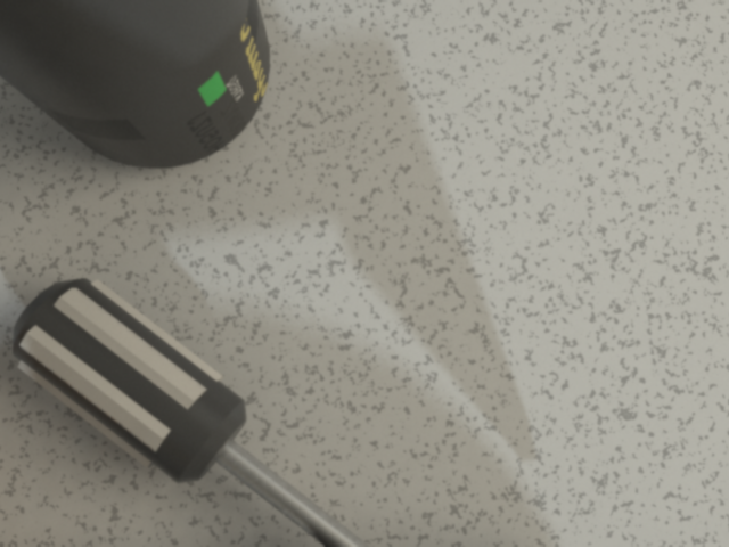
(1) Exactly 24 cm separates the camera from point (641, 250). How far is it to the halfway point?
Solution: Going by the figure you gave, it's 12 cm.
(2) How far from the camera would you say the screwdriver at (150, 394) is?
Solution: The depth of the screwdriver at (150, 394) is 20.2 cm.
